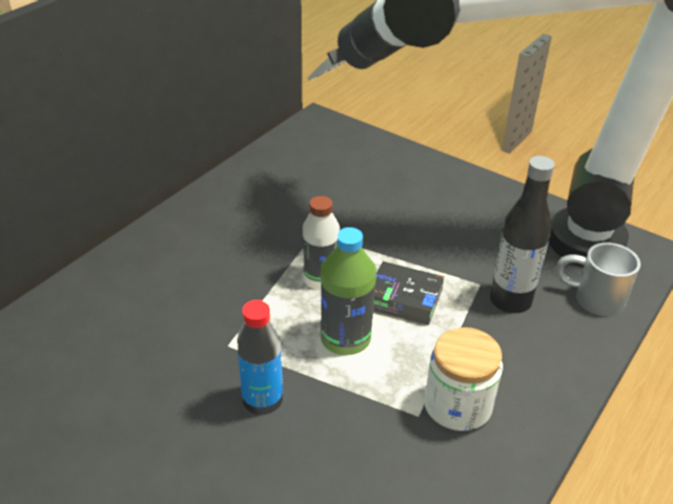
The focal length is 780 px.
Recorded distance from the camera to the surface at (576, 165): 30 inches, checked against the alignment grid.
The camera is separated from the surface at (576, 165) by 30 inches.
